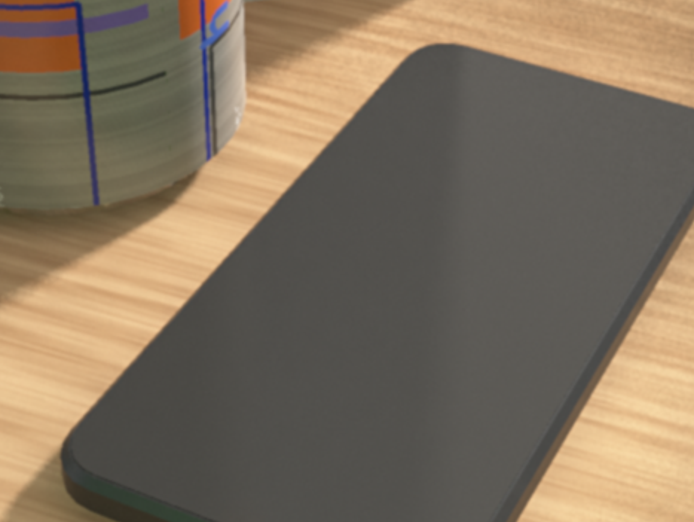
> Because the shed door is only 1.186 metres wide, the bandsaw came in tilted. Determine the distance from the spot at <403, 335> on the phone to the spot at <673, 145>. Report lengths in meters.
Approx. 0.082 metres.
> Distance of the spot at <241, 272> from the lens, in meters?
Approx. 0.337 metres.
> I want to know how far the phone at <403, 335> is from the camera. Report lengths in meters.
Approx. 0.324 metres.
